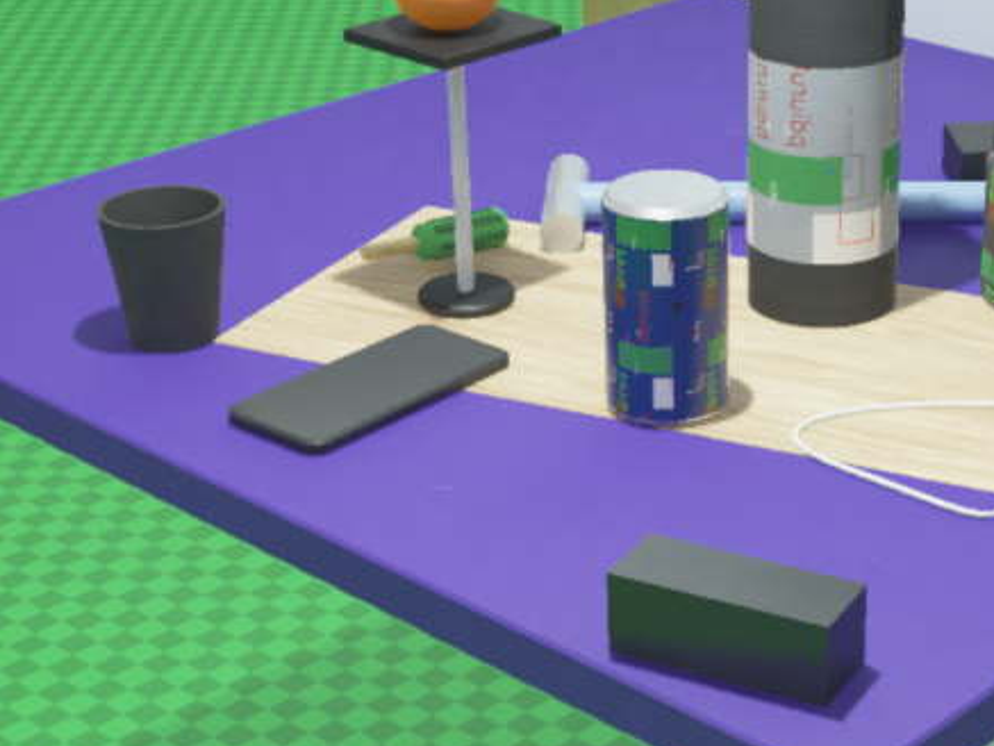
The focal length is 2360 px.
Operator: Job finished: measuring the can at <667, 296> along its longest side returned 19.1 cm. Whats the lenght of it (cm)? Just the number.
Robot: 19.1
